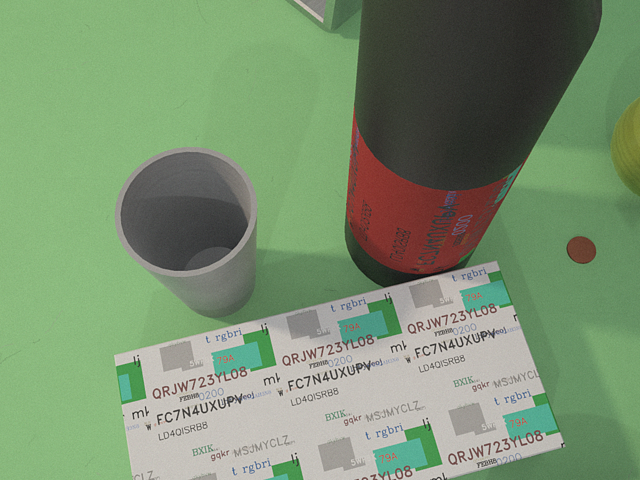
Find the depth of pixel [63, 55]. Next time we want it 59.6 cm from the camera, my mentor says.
53 cm

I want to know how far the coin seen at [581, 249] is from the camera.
46.9 cm

